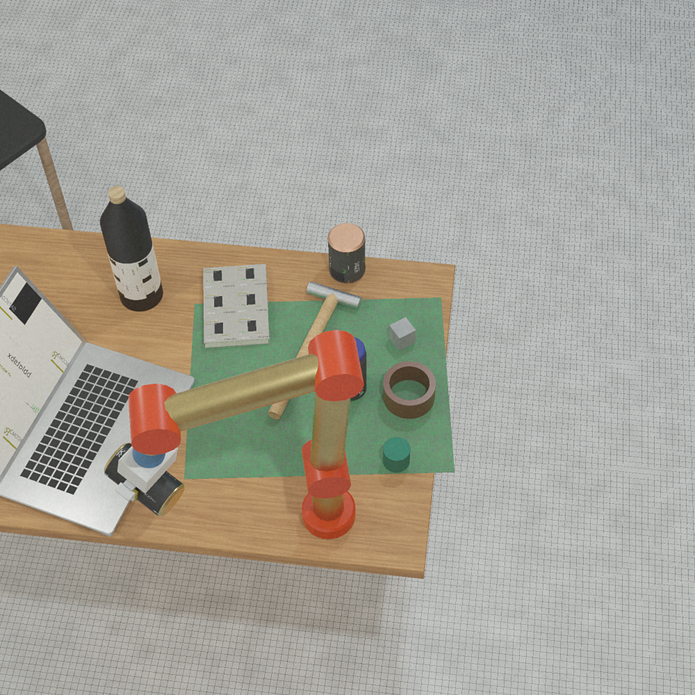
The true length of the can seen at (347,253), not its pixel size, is 12 cm.
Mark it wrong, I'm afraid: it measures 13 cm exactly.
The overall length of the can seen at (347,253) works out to 13 cm.
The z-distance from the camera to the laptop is 254 cm.
